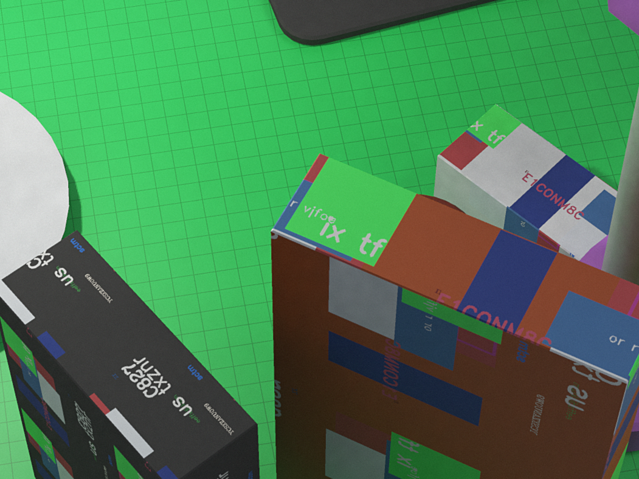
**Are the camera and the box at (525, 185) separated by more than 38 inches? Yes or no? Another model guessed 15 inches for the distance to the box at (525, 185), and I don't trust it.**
Yes

